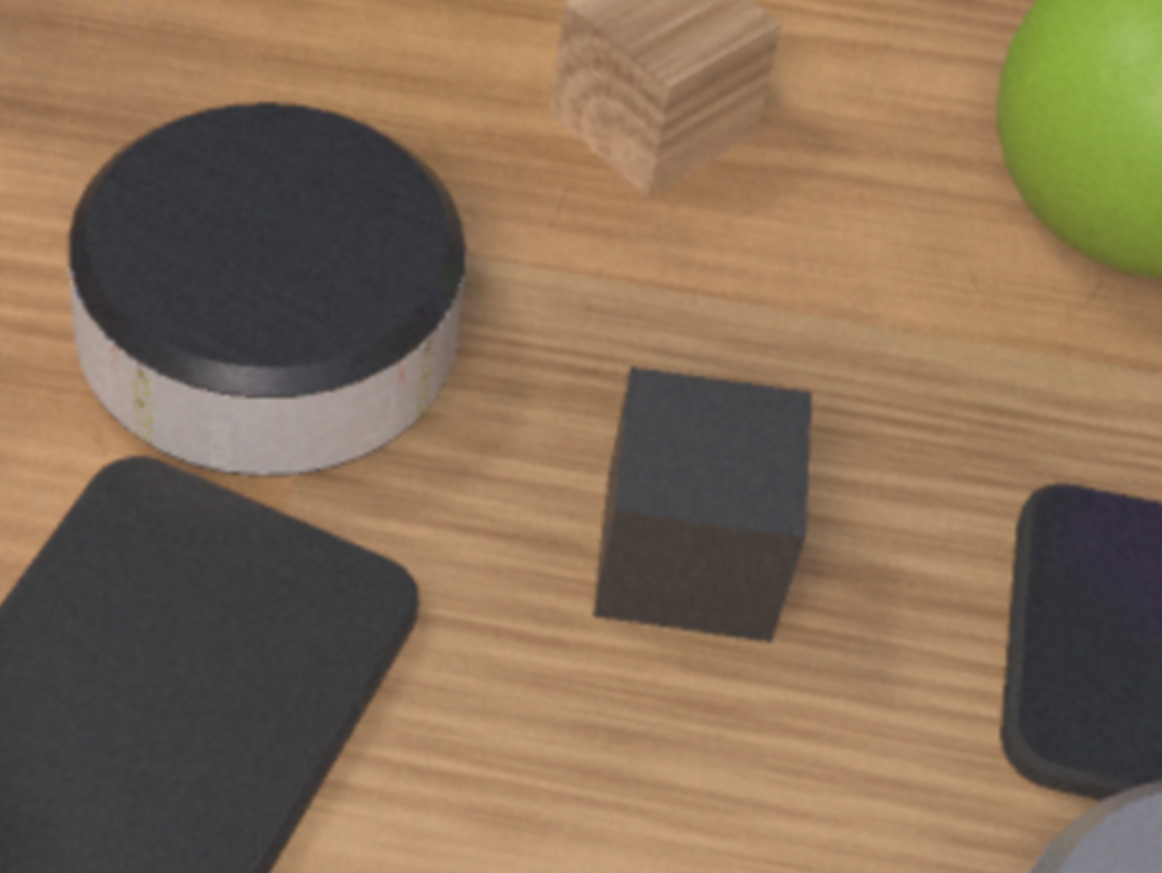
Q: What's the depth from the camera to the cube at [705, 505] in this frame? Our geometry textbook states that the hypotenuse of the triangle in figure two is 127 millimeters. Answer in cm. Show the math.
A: Actual size ≈ 3.9 cm
Edges: (606, 491), (804, 519)
Size in the image = √((804 - 606)² + (519 - 491)²) = 200 px
Focal length ≈ 2340 px
Depth = focal length × actual size / size in the image = 2340 × 3.9 / 200 = 45.6 cm
